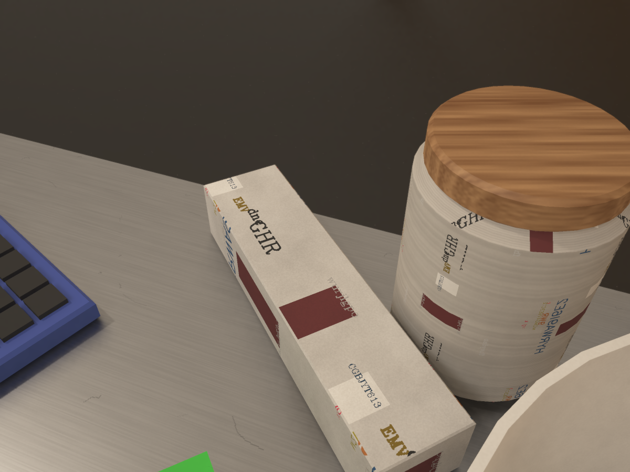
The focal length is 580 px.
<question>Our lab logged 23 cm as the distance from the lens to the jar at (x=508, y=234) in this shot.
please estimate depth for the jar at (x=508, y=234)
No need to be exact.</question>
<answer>23 cm</answer>
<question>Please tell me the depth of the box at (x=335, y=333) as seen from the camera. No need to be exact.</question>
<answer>approximately 29 cm</answer>
